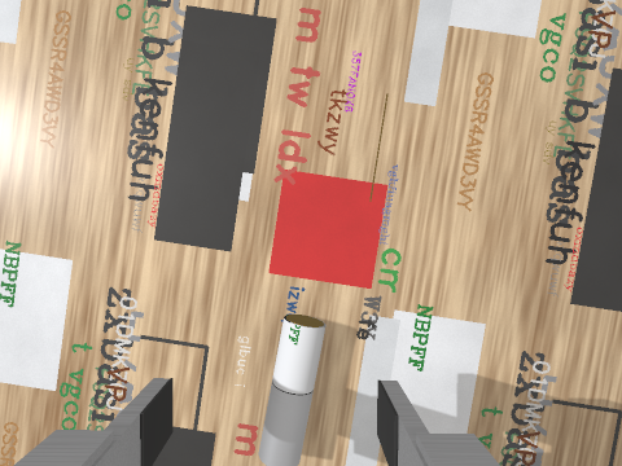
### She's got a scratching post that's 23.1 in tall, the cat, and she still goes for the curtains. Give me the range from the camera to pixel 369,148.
Approx. 7.5 in.

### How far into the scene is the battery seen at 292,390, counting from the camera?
Approx. 6.8 in.

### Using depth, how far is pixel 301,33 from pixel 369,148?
Approx. 2.7 in.

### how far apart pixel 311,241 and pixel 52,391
Approx. 6.3 in.

